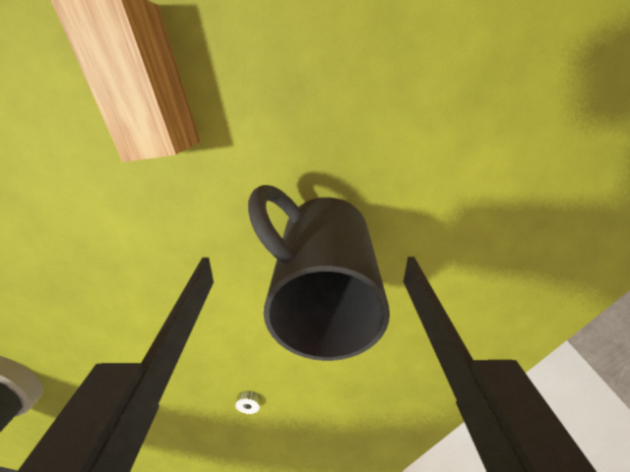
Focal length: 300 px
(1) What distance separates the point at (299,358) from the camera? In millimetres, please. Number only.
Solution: 308
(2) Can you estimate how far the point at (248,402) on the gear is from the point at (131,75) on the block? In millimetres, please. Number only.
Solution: 324
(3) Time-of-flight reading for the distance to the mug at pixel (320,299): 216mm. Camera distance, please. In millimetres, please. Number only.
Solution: 216
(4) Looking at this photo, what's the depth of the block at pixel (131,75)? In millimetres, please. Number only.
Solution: 153
